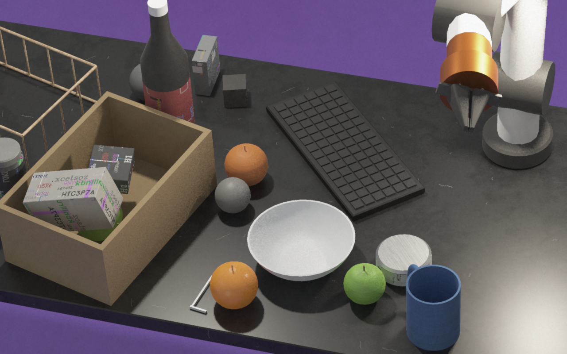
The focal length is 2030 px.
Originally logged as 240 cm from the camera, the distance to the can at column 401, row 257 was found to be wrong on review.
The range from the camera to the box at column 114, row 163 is 317 cm.
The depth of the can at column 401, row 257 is 308 cm.
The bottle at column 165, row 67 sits 318 cm from the camera.
